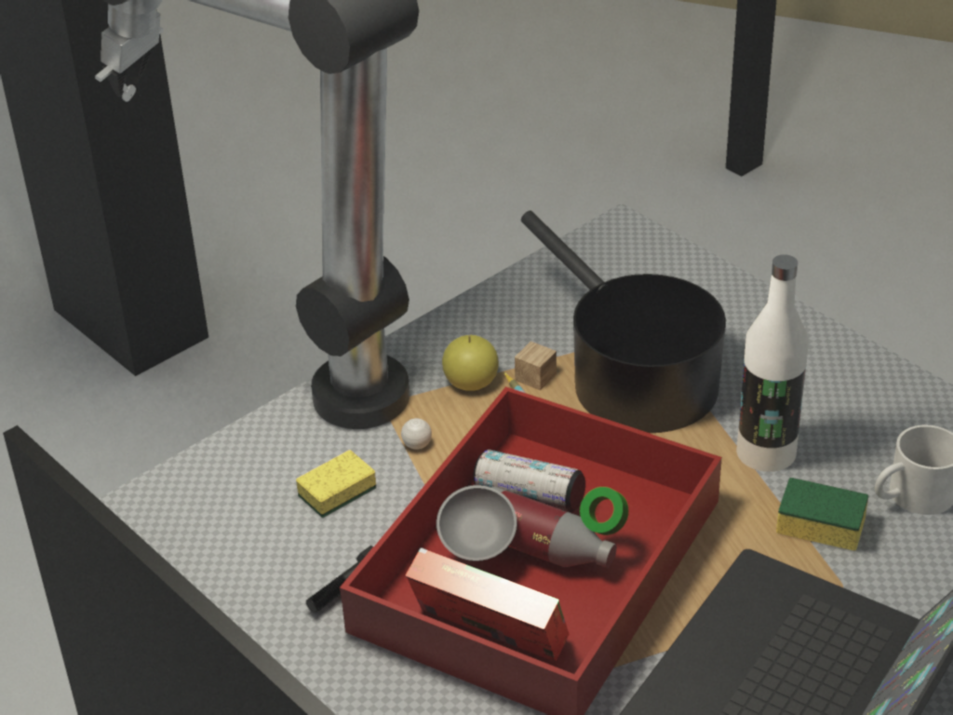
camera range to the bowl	208 cm
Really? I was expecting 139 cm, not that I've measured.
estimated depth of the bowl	208 cm
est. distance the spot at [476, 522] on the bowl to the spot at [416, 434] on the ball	20 cm
